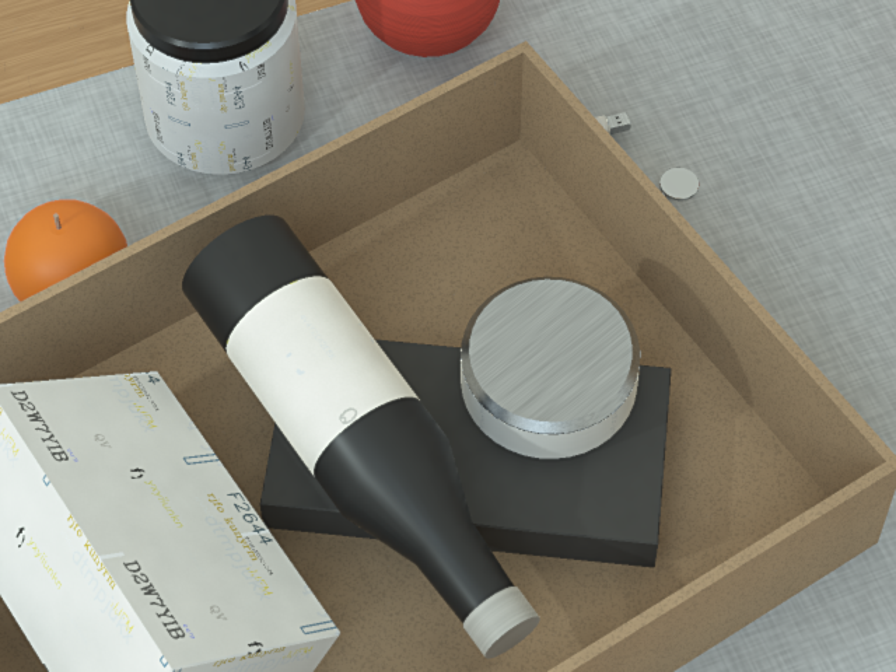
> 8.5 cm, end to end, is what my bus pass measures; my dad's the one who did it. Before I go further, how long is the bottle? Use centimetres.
approximately 23.5 cm
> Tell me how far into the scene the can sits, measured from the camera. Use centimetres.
approximately 106.7 cm
